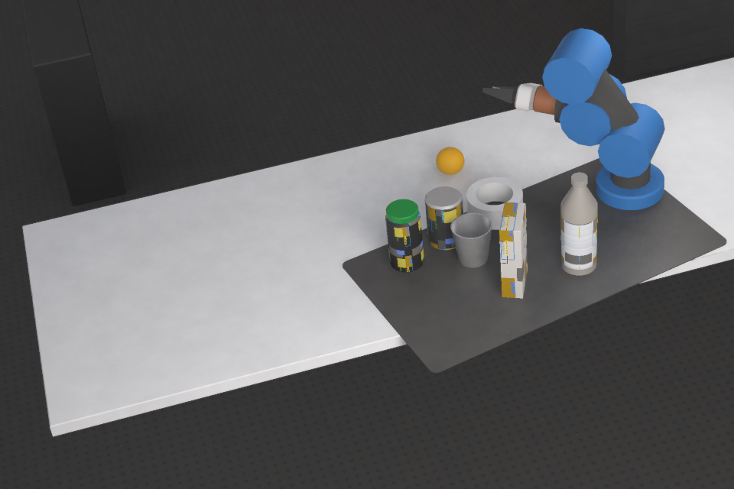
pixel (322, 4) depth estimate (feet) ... 16
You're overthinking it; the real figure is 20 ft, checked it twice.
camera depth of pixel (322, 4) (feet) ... 20
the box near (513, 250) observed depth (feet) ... 10
